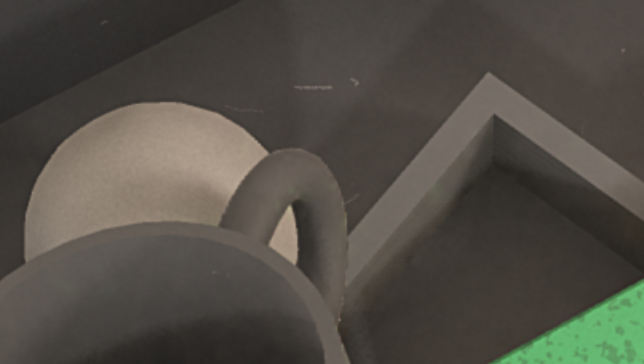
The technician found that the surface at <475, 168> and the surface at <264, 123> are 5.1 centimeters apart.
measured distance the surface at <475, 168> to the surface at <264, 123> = 5.1 centimeters
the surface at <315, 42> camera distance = 60 centimeters
